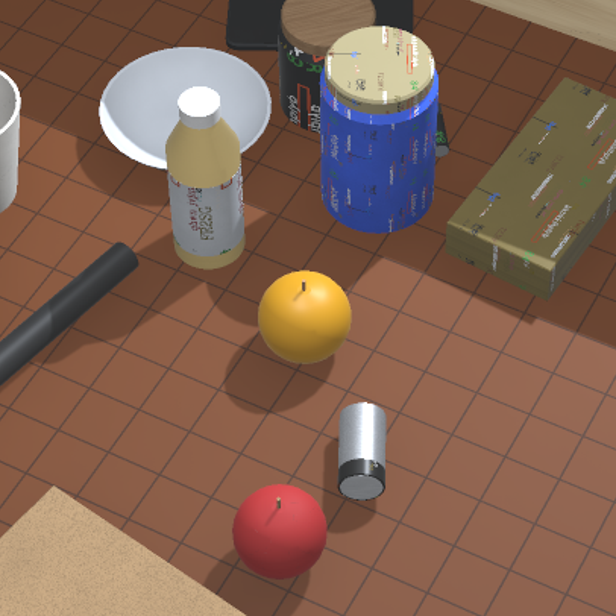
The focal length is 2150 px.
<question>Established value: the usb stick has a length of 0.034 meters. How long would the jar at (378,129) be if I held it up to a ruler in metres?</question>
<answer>0.16 meters.</answer>
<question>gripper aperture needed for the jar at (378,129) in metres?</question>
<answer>0.09 meters.</answer>
